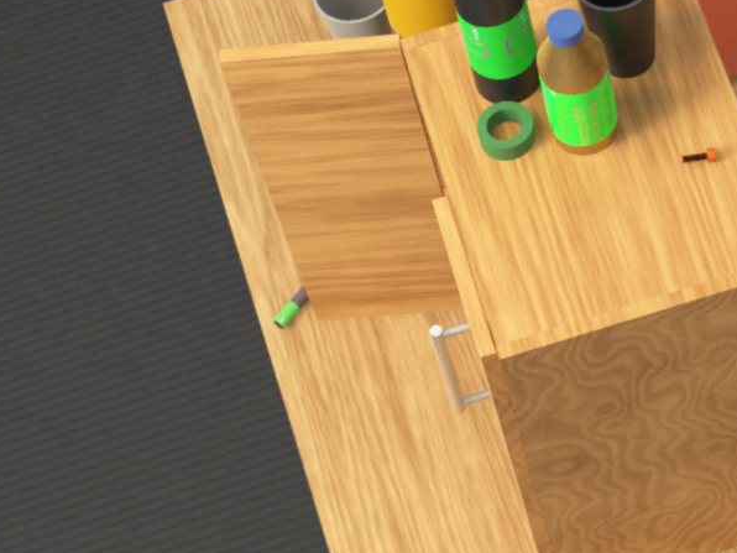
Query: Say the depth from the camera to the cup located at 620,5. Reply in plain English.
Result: Roughly 2.54m.
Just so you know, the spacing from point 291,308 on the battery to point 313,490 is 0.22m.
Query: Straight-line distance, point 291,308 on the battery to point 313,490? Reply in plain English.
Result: I get 0.22m.
